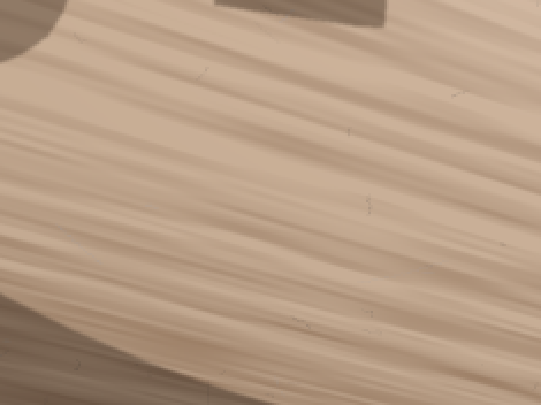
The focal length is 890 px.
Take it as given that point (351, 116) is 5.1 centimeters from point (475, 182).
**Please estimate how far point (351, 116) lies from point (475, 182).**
5.1 centimeters.

